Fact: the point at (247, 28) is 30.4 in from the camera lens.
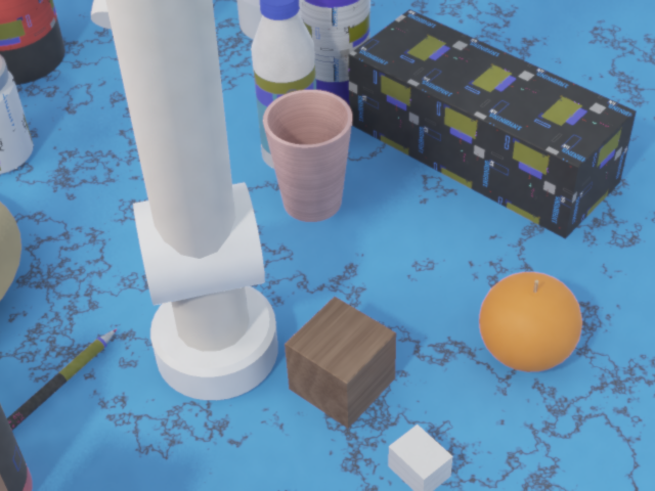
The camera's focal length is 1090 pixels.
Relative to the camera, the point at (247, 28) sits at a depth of 30.4 in.
